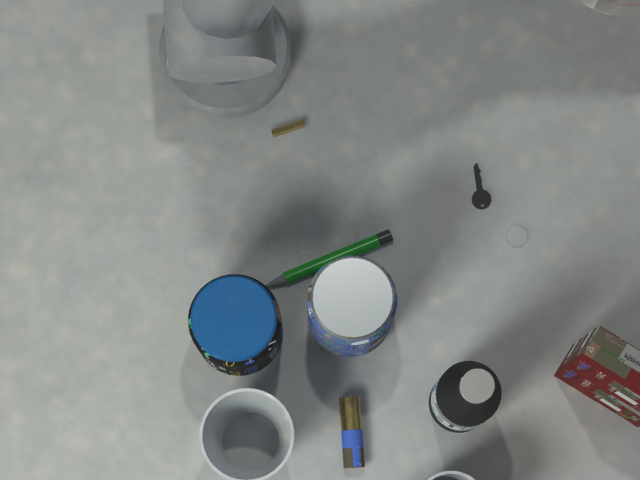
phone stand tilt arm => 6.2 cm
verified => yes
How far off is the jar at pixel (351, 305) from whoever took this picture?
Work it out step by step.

Real size ≈ 8.3 cm
Edges: (307, 306), (397, 306)
Size in the image = 397 - 307 = 90 px
Focal length ≈ 1910 px
Distance from the camera = focal length × real size / size in the image = 1910 × 8.3 / 90 = 176.1 cm
